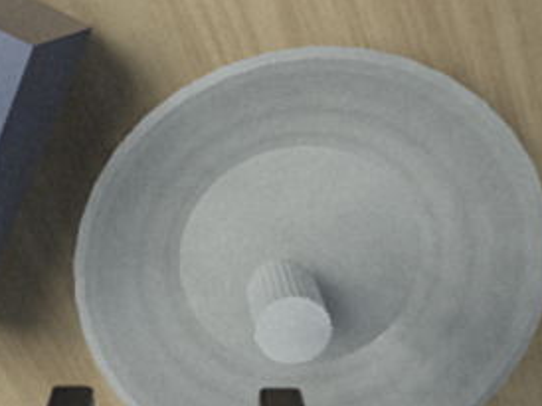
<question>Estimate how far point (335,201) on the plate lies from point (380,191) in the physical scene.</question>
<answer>0.6in</answer>
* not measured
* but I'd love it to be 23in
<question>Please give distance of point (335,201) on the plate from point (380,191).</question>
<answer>0.6in</answer>
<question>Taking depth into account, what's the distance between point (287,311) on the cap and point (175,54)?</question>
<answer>3.3in</answer>
